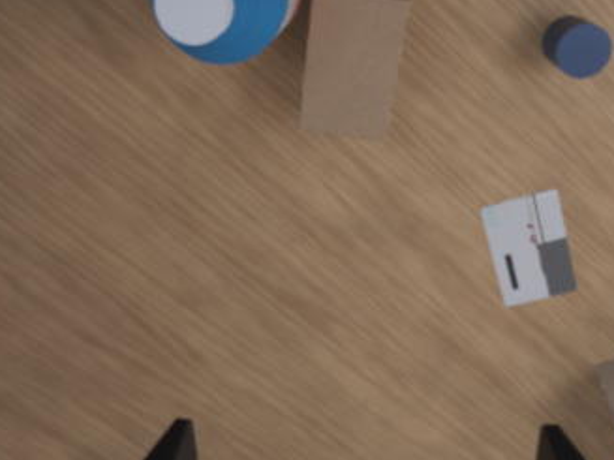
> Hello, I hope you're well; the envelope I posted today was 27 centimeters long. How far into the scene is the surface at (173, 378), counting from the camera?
In camera coordinates, the surface at (173, 378) has a depth of 54.1 centimeters.
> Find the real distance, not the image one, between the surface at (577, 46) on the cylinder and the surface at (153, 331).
The straight-line distance between the surface at (577, 46) on the cylinder and the surface at (153, 331) is 37.7 centimeters.
